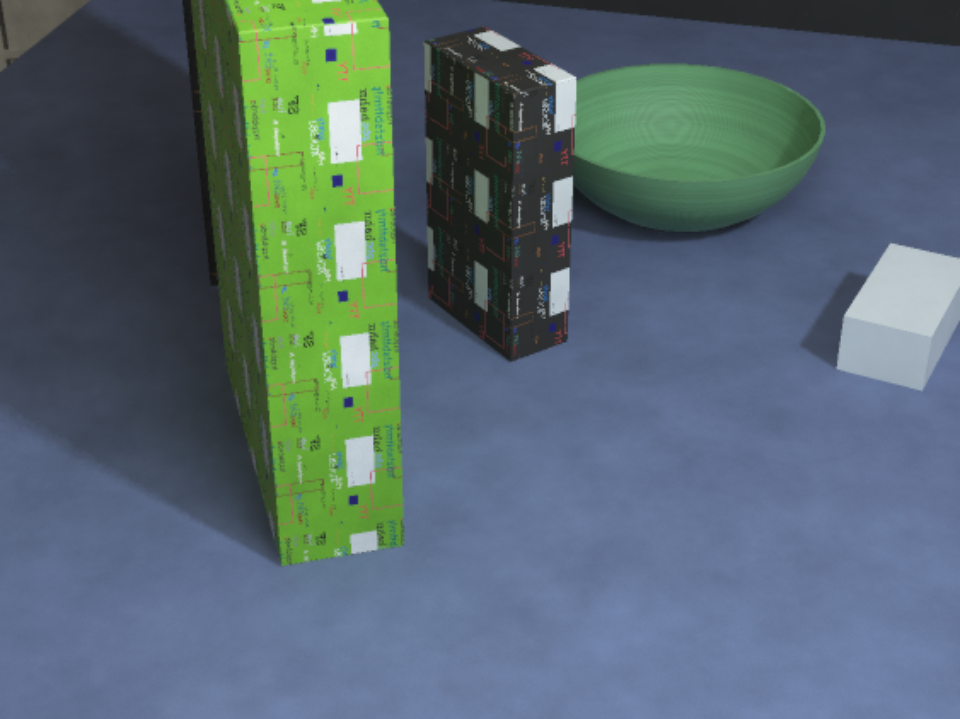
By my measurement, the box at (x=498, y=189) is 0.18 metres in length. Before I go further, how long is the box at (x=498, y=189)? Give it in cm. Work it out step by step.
True size = 18.0 cm (as stated)
No estimate is needed, so the answer is 18.0 cm.
